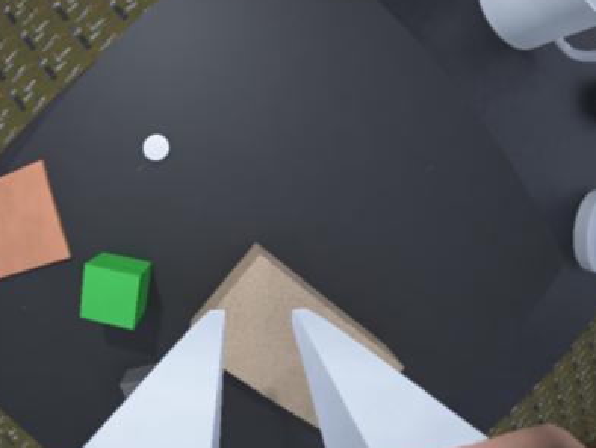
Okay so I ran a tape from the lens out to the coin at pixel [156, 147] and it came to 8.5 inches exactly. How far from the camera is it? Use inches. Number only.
8.5
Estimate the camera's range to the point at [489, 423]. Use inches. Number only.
11.9
